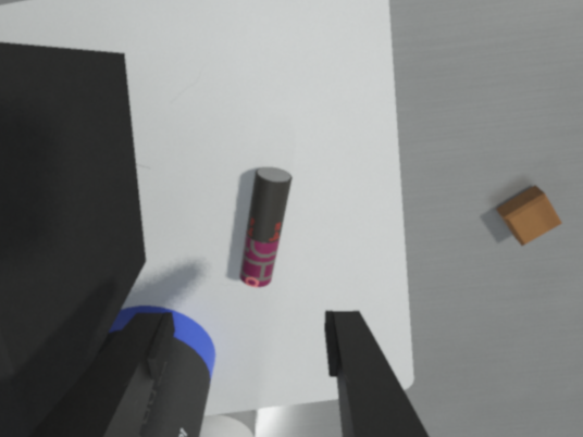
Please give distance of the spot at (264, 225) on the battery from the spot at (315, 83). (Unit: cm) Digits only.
5.7
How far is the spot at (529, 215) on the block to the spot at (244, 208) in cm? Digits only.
11.6
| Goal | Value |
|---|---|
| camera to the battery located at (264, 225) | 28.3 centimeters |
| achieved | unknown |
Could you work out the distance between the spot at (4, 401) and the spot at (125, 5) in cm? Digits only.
11.9
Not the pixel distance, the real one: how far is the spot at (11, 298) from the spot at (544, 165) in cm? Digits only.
18.4
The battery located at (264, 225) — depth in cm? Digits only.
16.5
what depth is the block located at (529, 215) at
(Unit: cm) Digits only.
16.8
